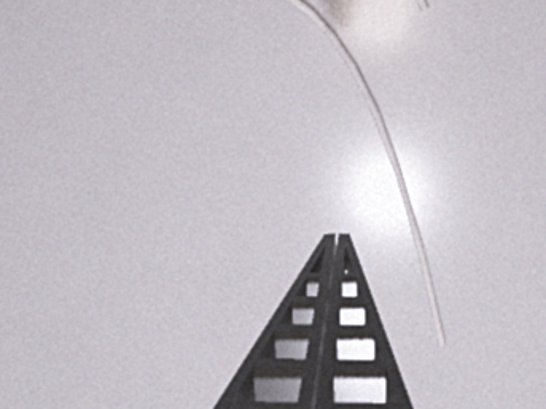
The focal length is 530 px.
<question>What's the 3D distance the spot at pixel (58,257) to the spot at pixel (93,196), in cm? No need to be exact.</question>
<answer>5 centimeters</answer>
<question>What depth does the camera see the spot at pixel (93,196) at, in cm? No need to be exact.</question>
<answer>31 centimeters</answer>
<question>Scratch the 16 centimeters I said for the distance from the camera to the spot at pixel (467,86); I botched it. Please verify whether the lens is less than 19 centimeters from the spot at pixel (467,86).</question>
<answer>No</answer>
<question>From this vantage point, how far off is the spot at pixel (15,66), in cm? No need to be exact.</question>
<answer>29 centimeters</answer>
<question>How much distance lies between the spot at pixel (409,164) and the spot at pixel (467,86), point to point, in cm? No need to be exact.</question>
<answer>5 centimeters</answer>
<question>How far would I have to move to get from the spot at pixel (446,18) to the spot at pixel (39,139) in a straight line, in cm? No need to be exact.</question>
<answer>22 centimeters</answer>
